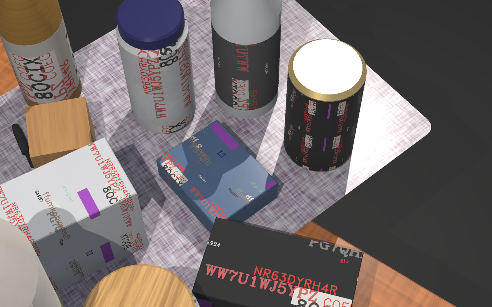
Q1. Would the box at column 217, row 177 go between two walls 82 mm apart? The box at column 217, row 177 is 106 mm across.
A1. No

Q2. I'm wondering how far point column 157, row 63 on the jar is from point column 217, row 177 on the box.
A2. 134 mm

